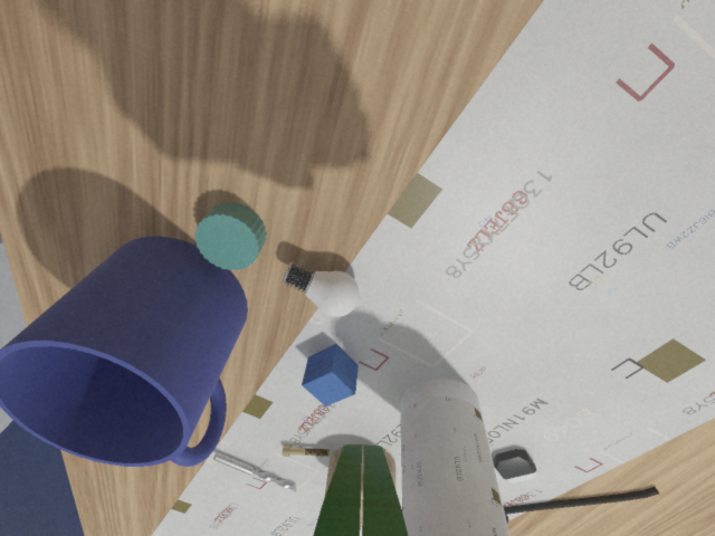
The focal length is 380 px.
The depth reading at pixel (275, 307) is 237 mm.
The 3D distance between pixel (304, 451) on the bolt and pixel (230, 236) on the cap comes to 204 mm.
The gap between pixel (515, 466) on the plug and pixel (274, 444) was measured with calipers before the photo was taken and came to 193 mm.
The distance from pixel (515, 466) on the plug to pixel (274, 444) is 193 mm.
